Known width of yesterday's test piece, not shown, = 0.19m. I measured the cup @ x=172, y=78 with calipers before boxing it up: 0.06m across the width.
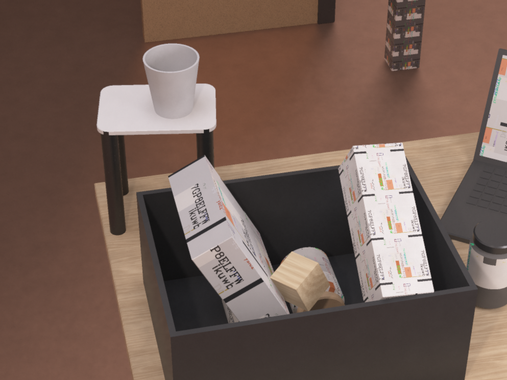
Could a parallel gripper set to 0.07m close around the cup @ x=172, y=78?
yes

